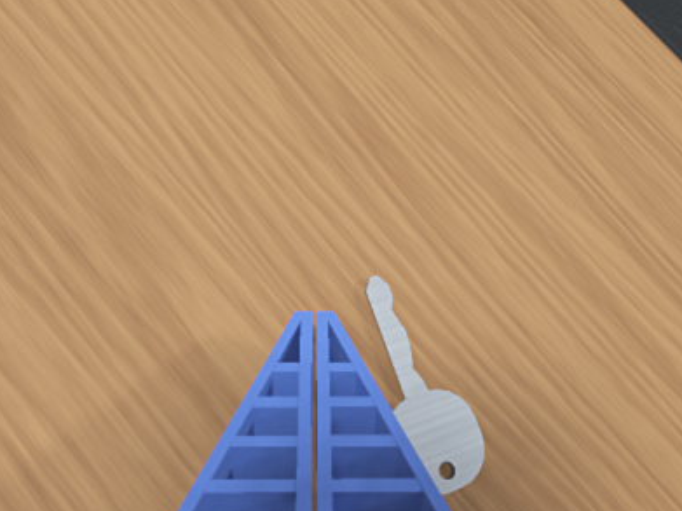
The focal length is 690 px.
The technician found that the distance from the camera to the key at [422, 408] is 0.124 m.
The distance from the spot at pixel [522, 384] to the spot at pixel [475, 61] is 0.07 m.
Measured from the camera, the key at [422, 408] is 0.124 m away.
